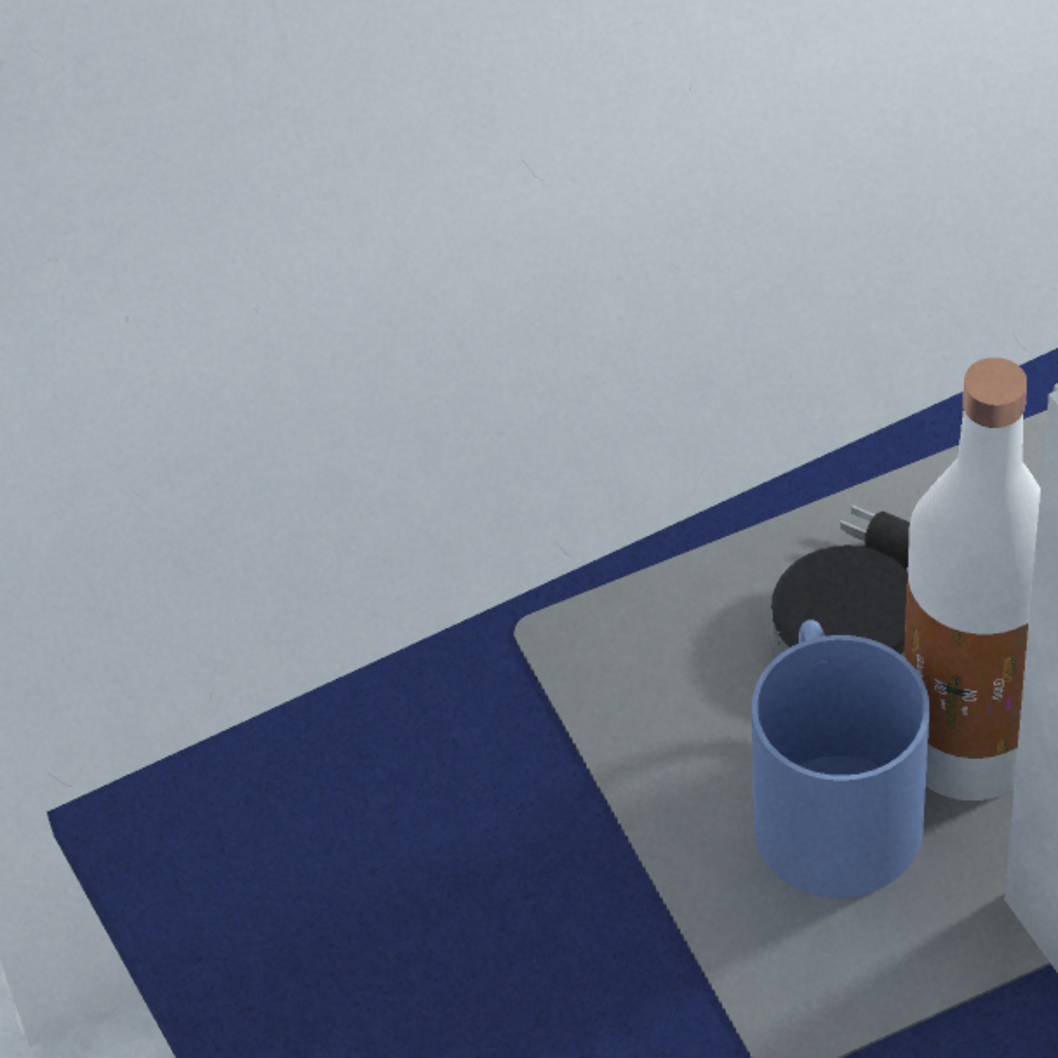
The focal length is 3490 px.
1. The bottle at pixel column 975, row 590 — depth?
5.7ft.
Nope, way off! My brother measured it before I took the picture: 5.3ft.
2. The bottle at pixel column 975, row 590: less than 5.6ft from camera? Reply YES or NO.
YES.
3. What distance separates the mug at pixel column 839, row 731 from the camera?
5.7ft.
